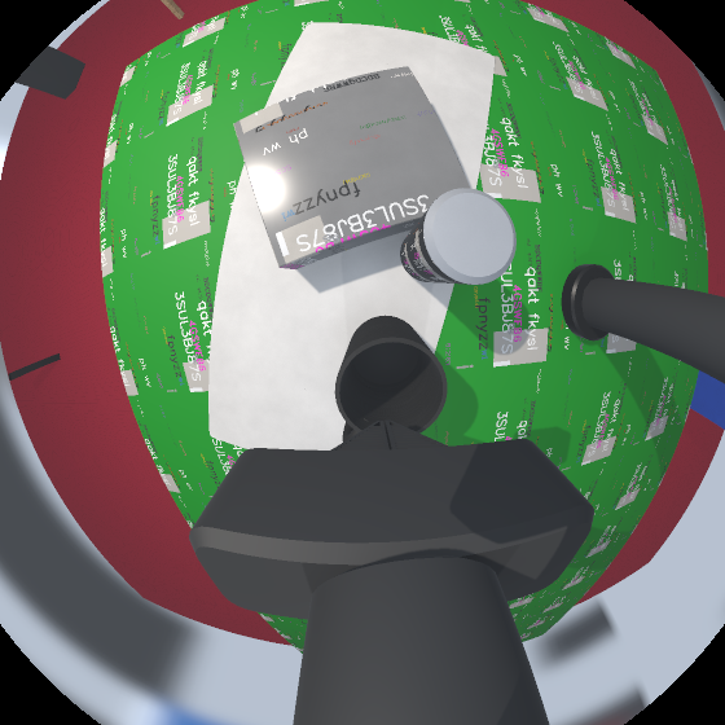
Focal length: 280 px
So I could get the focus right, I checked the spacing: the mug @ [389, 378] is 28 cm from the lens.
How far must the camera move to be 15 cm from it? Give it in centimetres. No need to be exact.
13 cm
